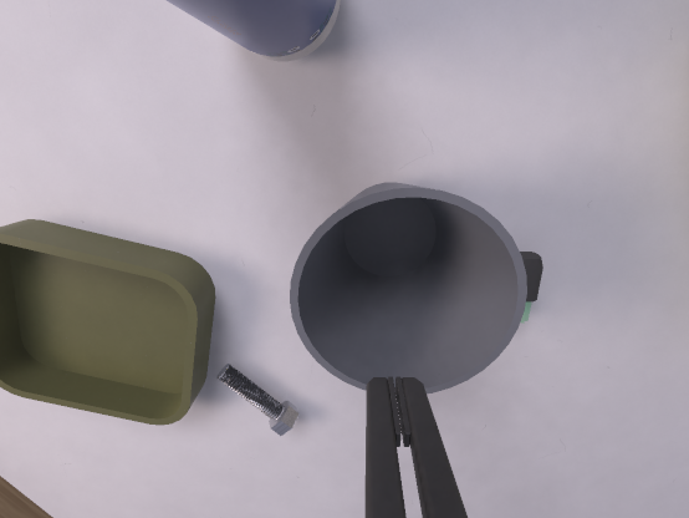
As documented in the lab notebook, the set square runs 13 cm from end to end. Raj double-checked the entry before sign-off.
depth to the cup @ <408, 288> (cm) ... 19
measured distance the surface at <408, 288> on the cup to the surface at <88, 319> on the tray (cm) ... 21
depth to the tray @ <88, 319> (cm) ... 23
